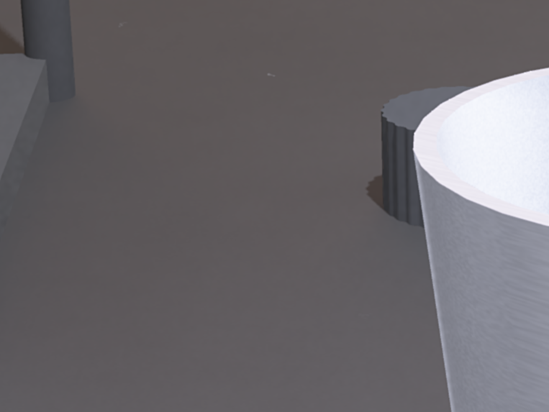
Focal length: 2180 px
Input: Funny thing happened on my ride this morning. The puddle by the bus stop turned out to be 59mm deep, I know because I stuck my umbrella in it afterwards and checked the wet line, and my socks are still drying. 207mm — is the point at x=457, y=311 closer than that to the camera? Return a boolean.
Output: False
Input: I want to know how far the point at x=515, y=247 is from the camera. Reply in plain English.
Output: It's roughly 263mm from the lens.
